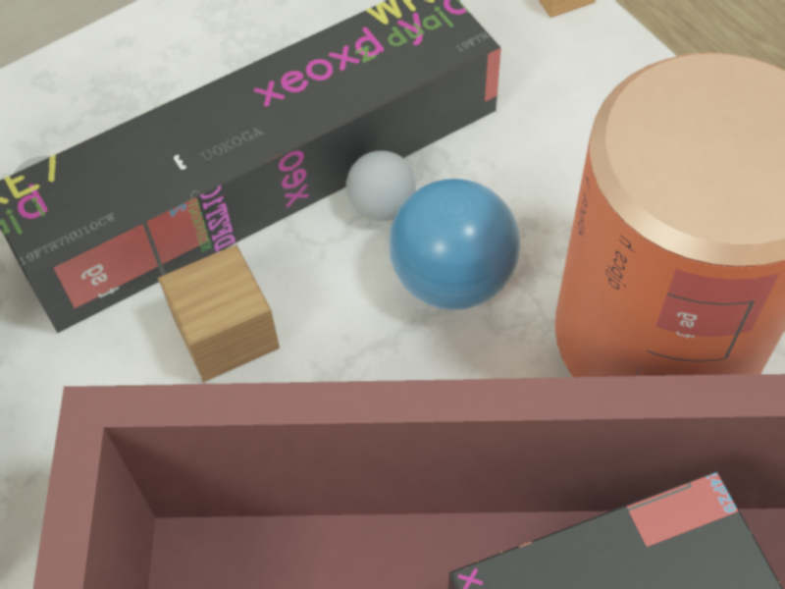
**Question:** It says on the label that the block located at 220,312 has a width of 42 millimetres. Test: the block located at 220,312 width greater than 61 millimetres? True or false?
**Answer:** False.

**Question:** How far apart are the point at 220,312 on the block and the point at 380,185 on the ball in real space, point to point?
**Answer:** 106 millimetres.

